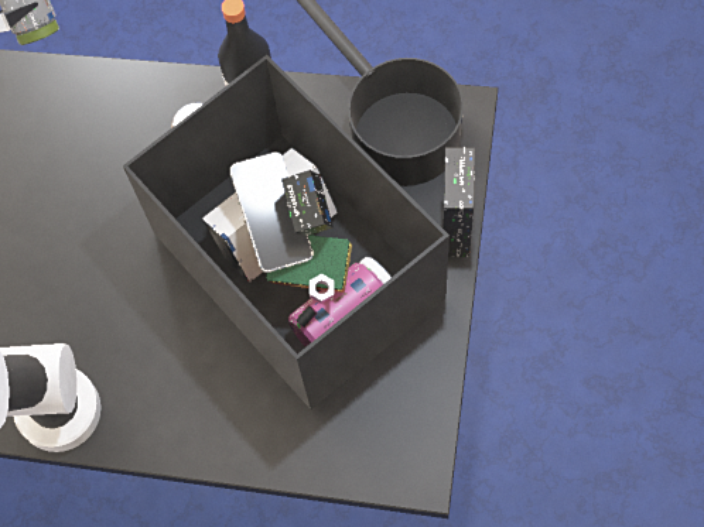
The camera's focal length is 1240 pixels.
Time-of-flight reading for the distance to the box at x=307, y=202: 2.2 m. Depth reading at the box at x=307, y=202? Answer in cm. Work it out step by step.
Distance ≈ 220.0 cm (as stated)
No estimate is needed, so the answer is 220.0 cm.
